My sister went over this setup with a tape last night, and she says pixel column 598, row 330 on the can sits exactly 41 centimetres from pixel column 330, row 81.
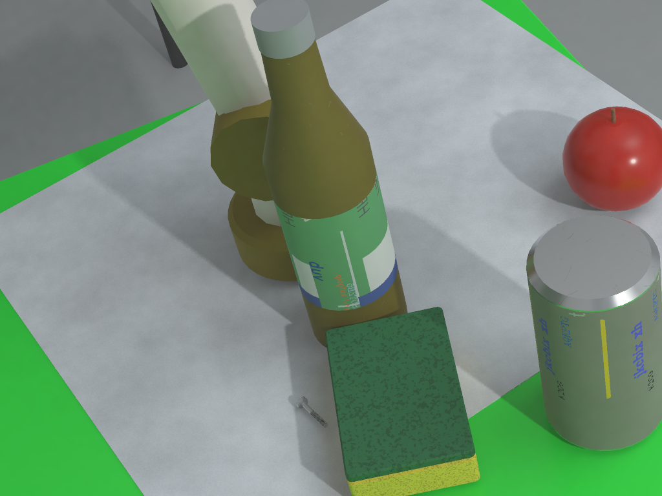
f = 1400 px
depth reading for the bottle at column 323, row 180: 75 centimetres
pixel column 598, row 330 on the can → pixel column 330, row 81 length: 41 centimetres
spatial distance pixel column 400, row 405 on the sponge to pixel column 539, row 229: 18 centimetres
